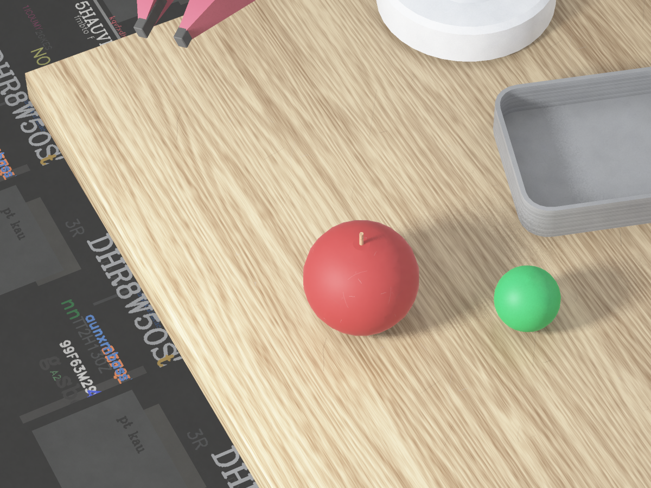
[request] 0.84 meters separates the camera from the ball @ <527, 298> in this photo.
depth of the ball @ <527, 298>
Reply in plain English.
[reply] Based on your figure, 0.84 meters.
